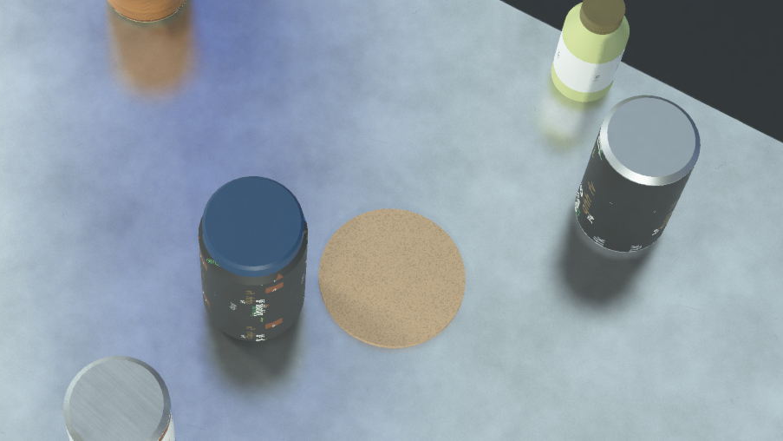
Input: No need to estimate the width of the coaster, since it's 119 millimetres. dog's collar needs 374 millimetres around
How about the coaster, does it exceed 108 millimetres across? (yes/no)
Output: Yes.
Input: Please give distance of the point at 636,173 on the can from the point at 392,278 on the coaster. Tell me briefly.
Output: Straight line: 226 millimetres.
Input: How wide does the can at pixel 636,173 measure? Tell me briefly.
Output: 75 millimetres wide.
